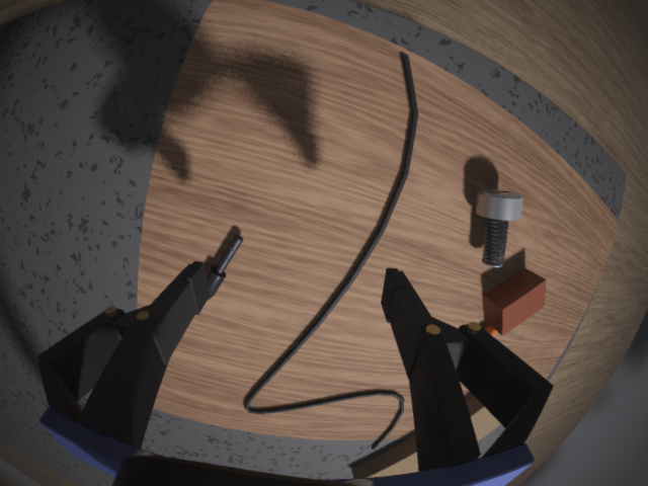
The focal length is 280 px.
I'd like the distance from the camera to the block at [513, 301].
20.4 centimeters
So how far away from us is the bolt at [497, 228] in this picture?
18.5 centimeters
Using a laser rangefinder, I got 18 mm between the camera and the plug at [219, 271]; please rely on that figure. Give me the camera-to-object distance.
18 mm can't be right. It looks like about 18 centimeters.
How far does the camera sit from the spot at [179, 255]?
18.2 centimeters
